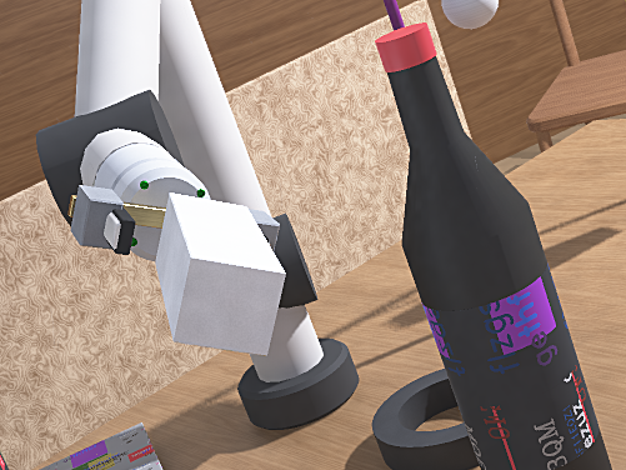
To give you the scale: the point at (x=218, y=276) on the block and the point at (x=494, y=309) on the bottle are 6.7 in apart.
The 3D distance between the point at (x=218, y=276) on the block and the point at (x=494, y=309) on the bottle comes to 6.7 in.
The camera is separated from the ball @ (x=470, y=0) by 35 in.
